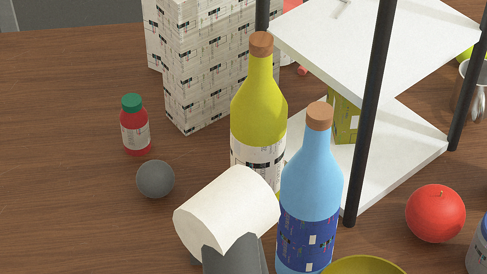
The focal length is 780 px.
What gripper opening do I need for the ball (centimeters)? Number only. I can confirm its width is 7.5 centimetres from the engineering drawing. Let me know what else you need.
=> 7.5
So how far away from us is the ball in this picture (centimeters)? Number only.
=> 150.6
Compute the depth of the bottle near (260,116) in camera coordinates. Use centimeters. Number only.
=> 133.9
